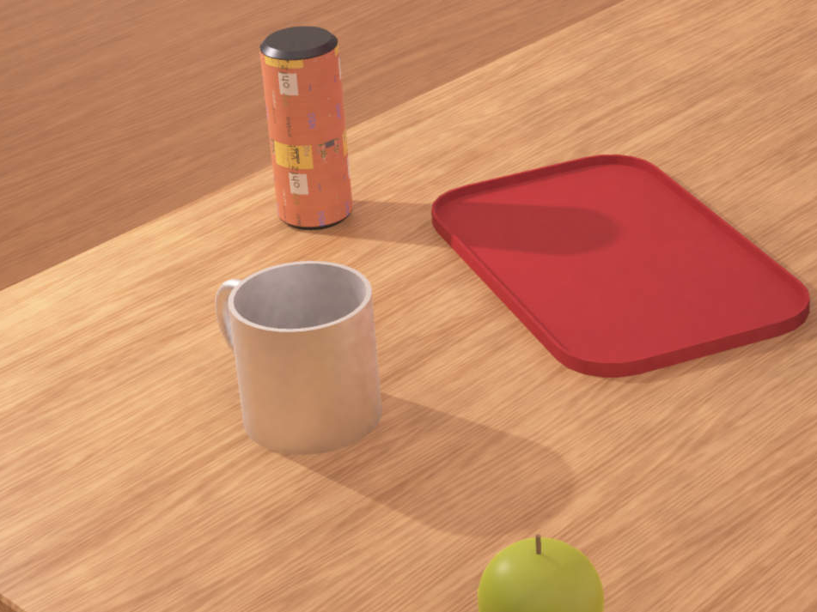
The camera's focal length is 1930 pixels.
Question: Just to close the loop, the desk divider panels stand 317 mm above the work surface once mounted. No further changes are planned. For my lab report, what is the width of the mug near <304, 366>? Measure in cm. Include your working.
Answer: Distance from the camera ≈ 109.8 cm
Endpoints: (236, 364), (376, 351)
Size in the image = √((376 − 236)² + (364 − 351)²) = 141 px
Real size = distance from the camera × size in the image / focal length = 109.8 × 141 / 1930 = 8.0 cm
